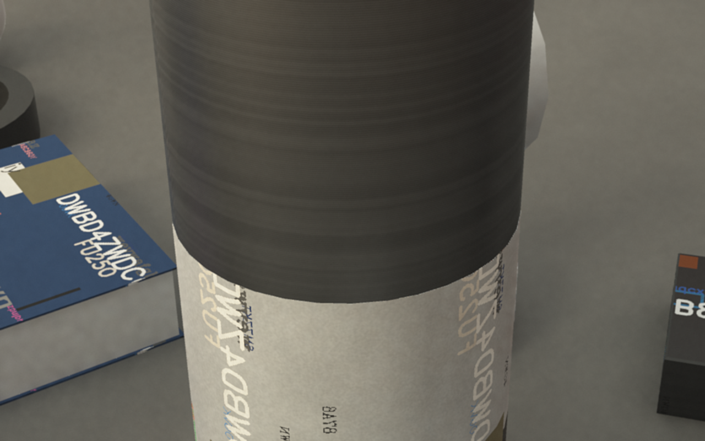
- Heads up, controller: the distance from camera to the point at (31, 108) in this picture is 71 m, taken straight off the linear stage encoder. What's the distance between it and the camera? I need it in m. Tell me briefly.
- That 71 m doesn't fit this picture. I'd estimate 0.664 m.
